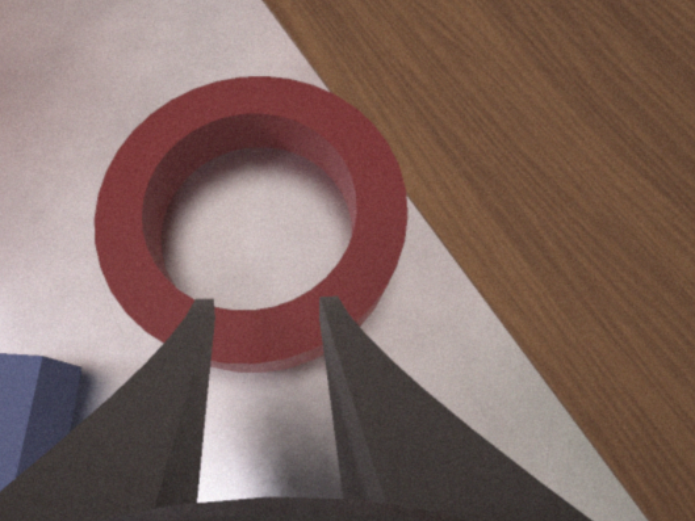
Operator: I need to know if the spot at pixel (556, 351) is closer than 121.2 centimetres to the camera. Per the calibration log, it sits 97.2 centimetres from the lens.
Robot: yes
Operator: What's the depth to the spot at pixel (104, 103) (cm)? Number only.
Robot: 23.1
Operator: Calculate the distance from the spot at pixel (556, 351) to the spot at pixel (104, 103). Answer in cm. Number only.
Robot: 91.7
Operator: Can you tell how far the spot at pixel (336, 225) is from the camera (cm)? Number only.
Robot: 21.7
